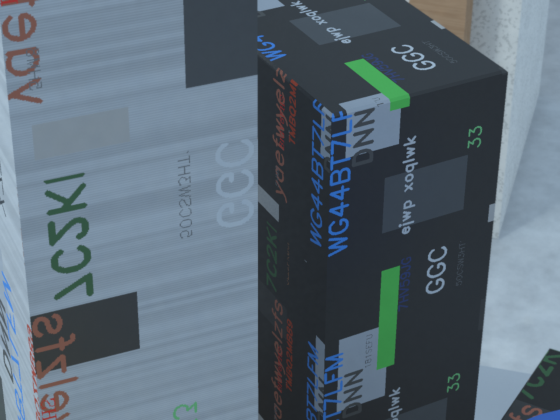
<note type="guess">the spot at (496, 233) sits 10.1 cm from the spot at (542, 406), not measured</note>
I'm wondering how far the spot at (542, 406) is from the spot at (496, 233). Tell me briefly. About 184 cm apart.
